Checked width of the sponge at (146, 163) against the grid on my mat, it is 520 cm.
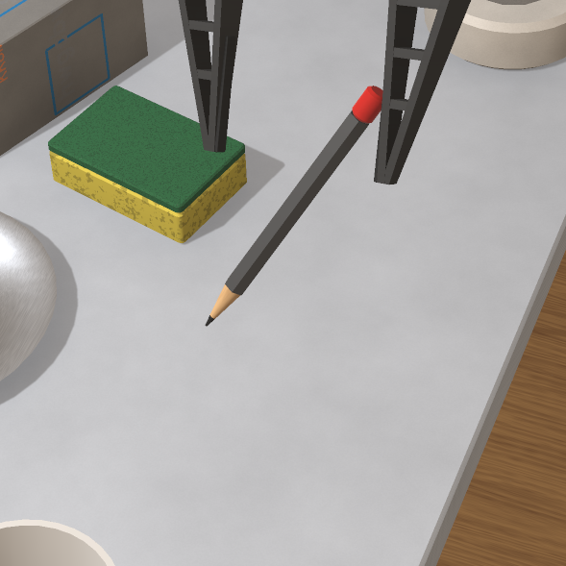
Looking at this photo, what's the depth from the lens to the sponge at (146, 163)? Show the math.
520 cm can't be right, so I'll go by the picture.
Actual span ≈ 6.7 cm
Edge pixels: (121, 213), (172, 111)
Apparent span = √((172 − 121)² + (213 − 111)²) = 114 px
Focal length ≈ 1790 px
Depth = focal length × actual span / apparent span = 1790 × 6.7 / 114 = 105.2 cm
